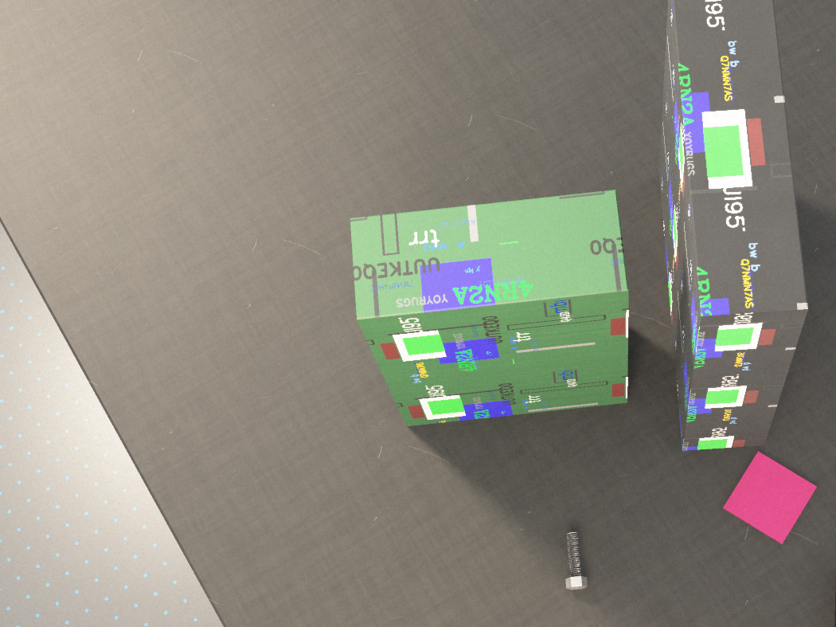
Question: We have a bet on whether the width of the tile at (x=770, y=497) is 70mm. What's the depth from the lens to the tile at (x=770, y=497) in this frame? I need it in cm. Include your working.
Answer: True size ≈ 4.6 cm
Opposite edges: (741, 479), (798, 515)
Size in the image = √((798 - 741)² + (515 - 479)²) = 67 px
Focal length ≈ 1700 px
Distance = focal length · true size / size in the image = 1700 · 4.6 / 67 = 116.7 cm
